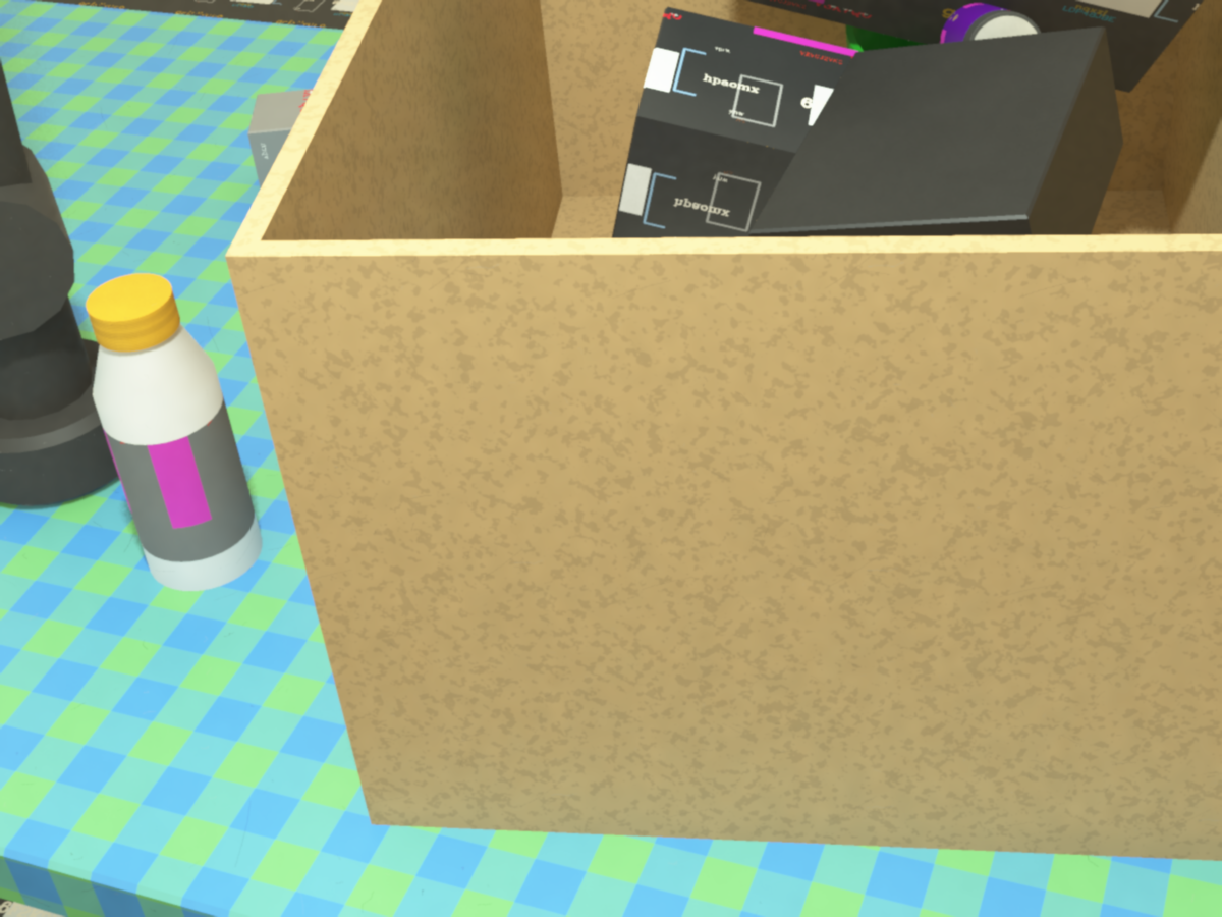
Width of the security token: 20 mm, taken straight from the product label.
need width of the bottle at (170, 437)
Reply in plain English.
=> The true width of the bottle at (170, 437) is 44 mm.
